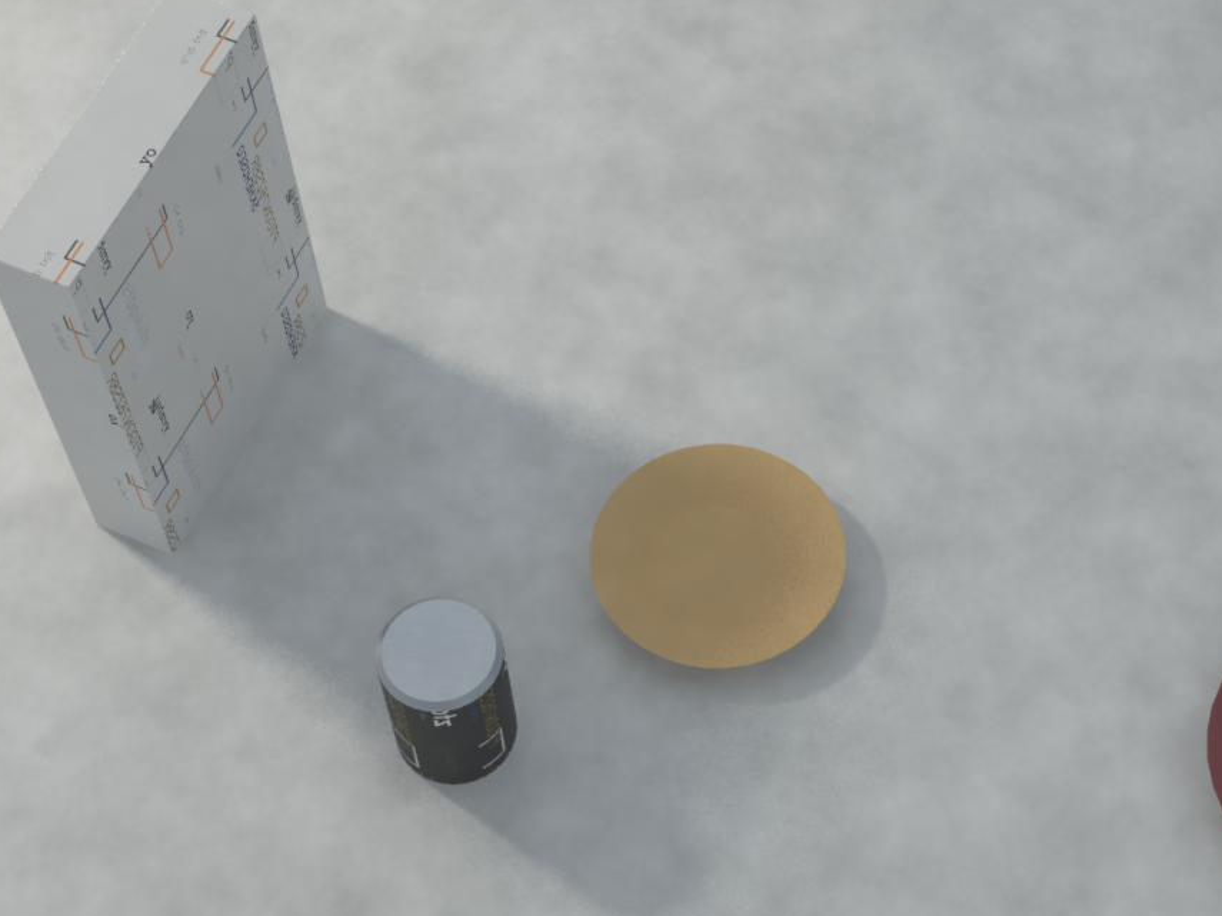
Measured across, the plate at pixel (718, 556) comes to 0.16 metres.
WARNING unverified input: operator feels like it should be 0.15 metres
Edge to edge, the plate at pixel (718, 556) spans 0.16 metres.
